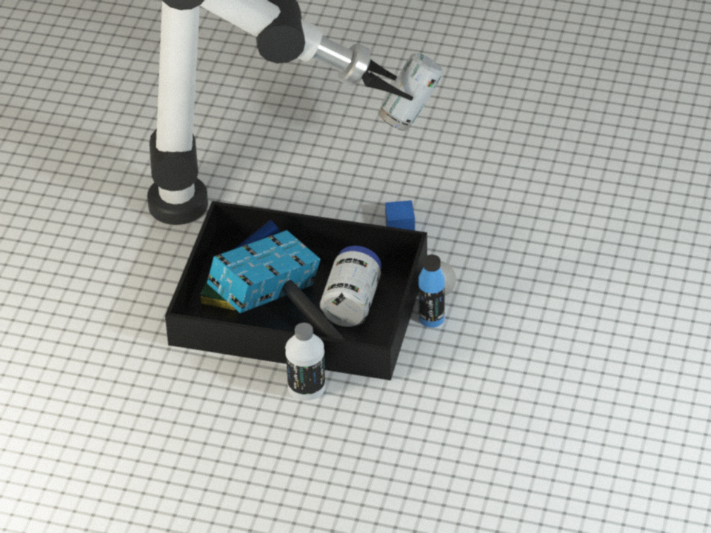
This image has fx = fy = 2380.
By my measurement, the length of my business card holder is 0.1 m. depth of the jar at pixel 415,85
Around 4.25 m.
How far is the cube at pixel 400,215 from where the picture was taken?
Depth: 4.32 m.
